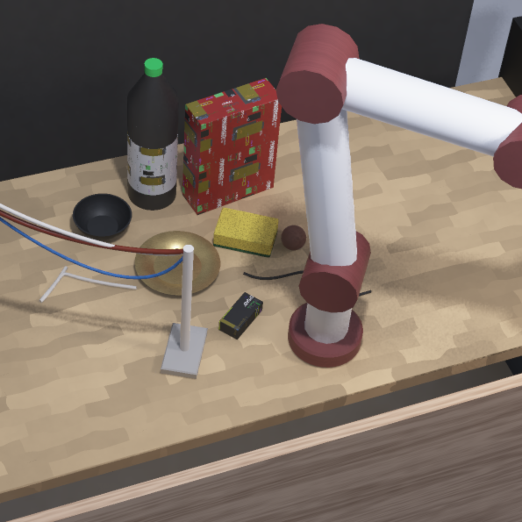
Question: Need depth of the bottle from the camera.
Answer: 8.2 feet.

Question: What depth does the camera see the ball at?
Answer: 8.4 feet.

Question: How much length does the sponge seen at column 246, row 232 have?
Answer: 0.3 feet.

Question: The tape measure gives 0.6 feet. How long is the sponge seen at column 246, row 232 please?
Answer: 0.6 feet.

